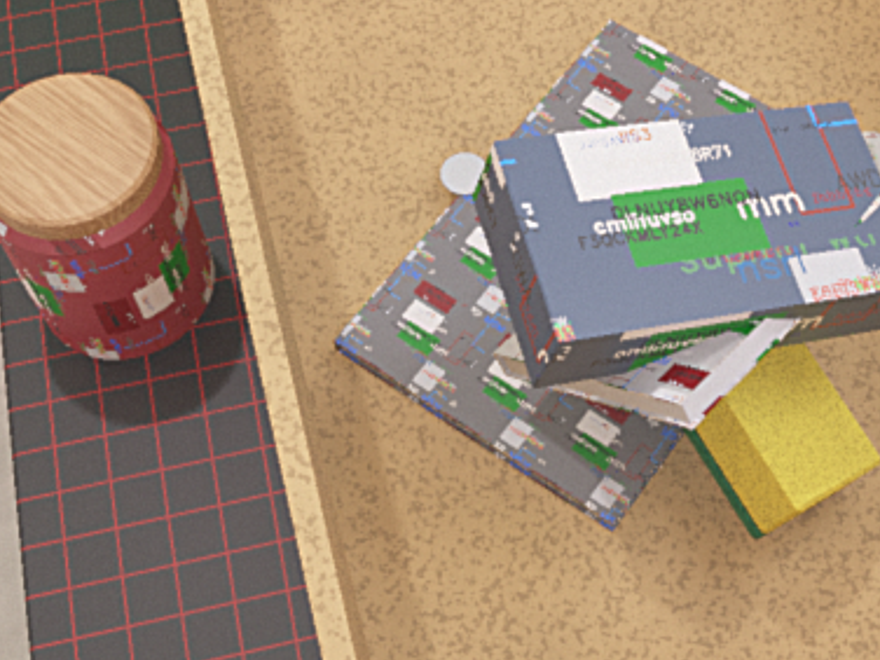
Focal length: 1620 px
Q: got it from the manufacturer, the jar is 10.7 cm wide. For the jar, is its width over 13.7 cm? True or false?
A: false
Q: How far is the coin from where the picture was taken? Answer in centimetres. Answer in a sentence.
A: Measured from the camera, the coin is 105.3 cm away.
